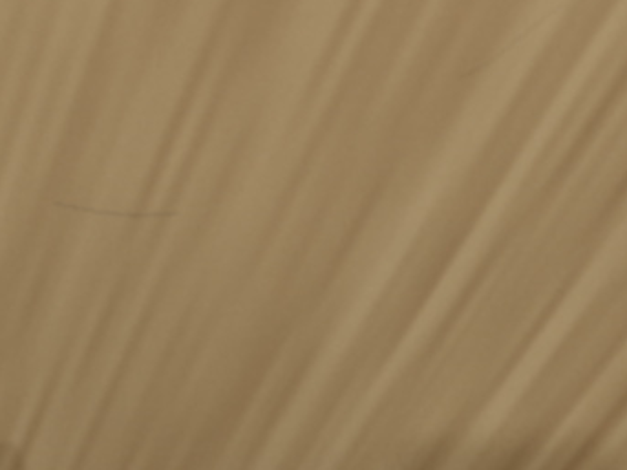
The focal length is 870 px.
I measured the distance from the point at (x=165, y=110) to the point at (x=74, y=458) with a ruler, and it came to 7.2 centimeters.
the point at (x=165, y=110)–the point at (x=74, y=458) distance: 7.2 centimeters
